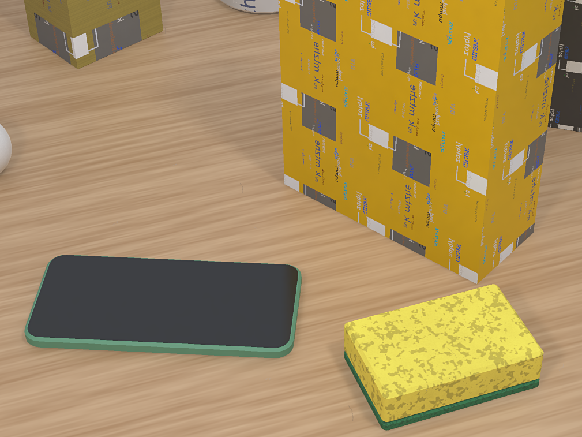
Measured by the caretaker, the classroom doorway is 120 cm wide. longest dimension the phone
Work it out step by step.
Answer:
Distance ≈ 76.6 cm
Edges: (35, 300), (297, 312)
Apparent span = sqrt((297 - 35)^2 + (312 - 300)^2) = 262 px
Focal length ≈ 1280 px
Real span = distance * apparent span / focal length = 76.6 * 262 / 1280 = 15.7 cm
